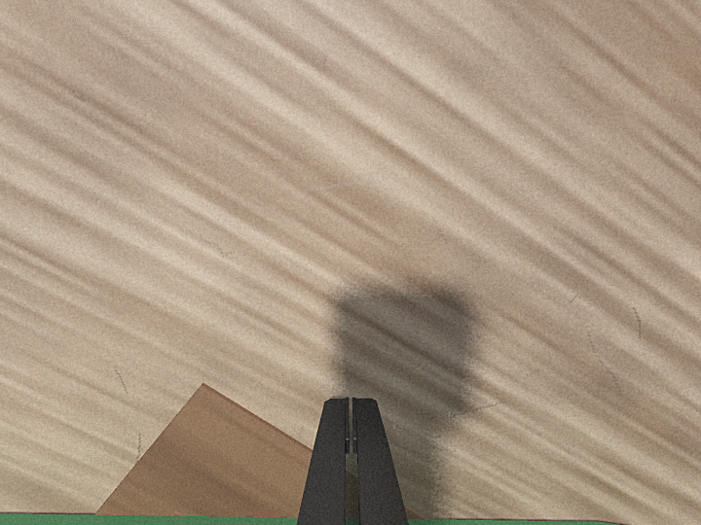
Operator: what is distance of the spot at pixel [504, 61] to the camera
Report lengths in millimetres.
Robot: 101 mm
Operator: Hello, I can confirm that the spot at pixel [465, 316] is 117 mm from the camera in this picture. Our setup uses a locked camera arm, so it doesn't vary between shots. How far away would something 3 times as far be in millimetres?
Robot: 351 mm
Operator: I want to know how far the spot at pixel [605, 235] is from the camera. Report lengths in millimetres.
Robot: 111 mm
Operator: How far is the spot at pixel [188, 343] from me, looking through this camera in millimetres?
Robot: 117 mm
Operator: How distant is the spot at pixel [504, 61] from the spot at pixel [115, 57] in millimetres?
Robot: 75 mm
